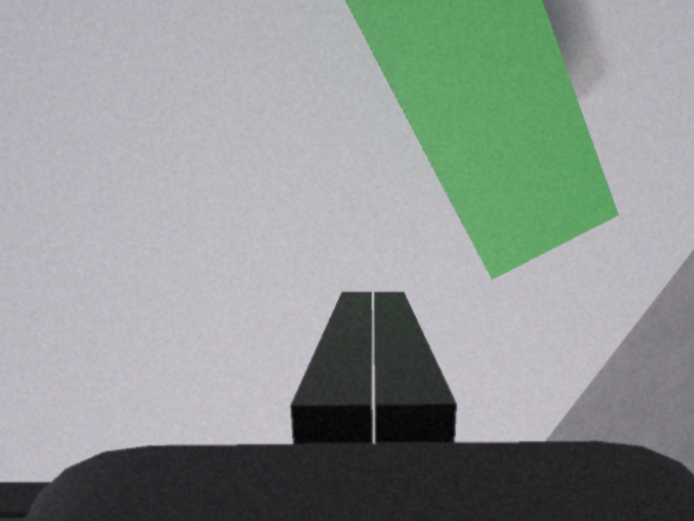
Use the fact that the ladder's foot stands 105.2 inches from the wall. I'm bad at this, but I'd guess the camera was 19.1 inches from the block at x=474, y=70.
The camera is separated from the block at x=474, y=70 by 9.2 inches.
